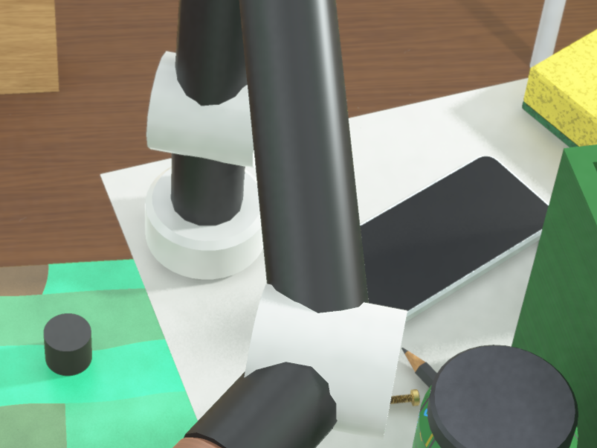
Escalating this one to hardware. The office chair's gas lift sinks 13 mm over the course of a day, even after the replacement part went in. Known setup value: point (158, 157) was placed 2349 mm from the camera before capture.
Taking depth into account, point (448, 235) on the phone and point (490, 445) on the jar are 262 mm apart.
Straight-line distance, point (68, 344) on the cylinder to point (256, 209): 143 mm.
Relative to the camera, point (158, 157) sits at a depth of 2349 mm.
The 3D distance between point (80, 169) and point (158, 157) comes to 108 mm.
